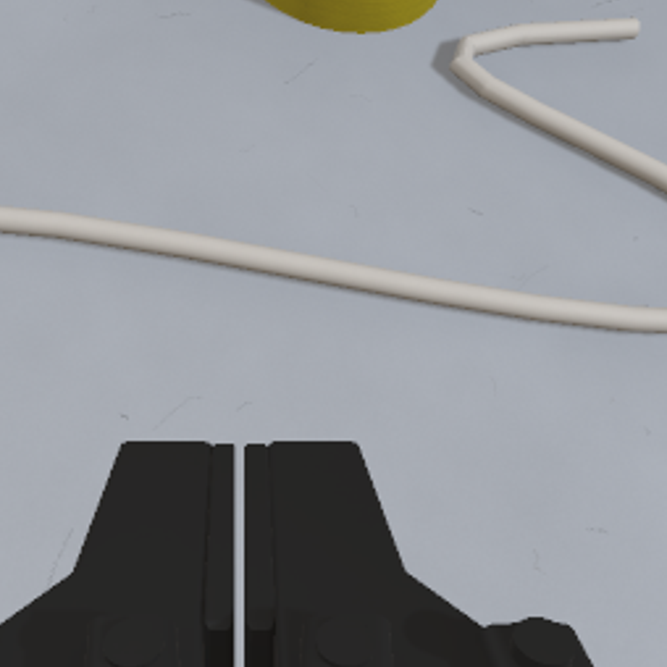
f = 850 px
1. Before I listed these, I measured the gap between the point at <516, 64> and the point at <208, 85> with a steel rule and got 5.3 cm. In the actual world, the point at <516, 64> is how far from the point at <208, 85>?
5.3 cm
